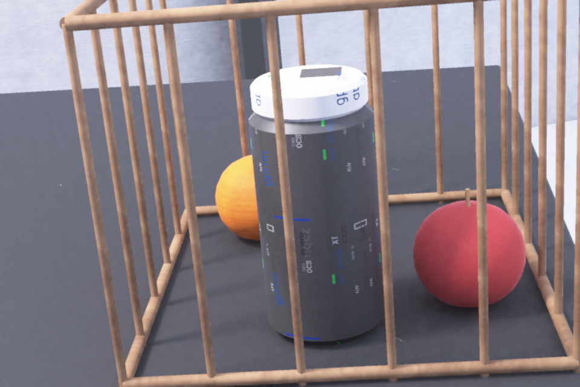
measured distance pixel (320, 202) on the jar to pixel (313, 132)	38 mm.
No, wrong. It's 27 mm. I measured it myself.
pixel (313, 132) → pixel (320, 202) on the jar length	27 mm.
